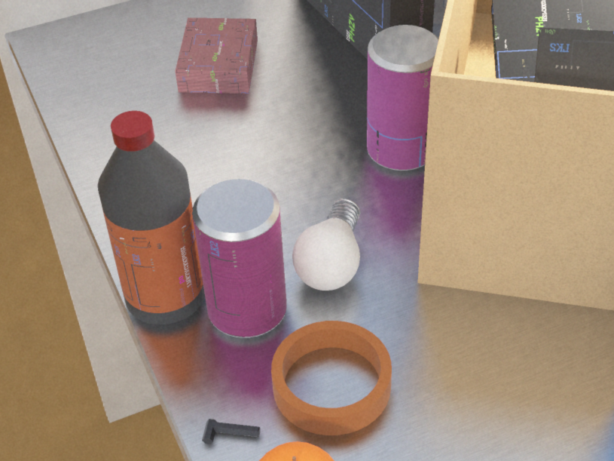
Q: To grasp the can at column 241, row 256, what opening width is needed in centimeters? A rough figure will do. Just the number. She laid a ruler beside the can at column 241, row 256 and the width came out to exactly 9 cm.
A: 9
